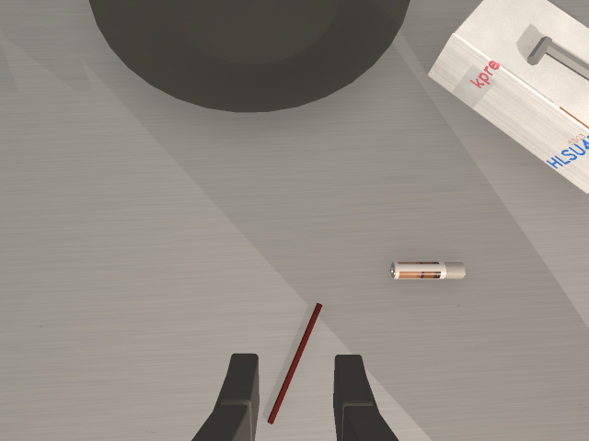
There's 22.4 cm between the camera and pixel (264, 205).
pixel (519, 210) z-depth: 22.7 cm
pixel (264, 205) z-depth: 22.4 cm
